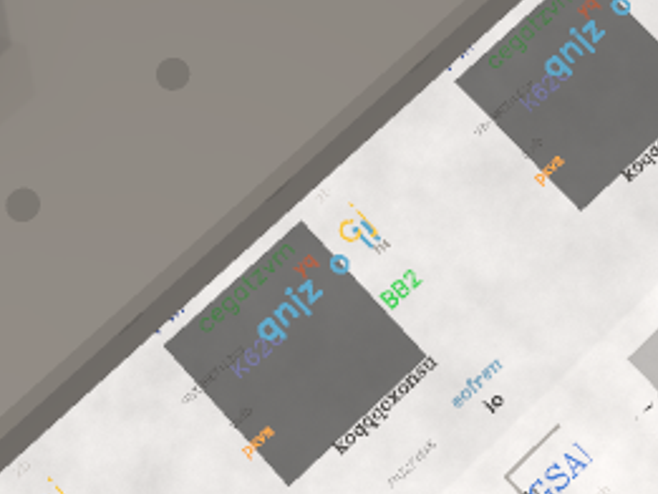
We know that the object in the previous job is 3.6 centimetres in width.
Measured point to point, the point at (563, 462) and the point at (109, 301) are 76 centimetres apart.
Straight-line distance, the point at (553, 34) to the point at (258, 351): 34 centimetres.
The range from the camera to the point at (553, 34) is 92 centimetres.
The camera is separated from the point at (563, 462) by 88 centimetres.
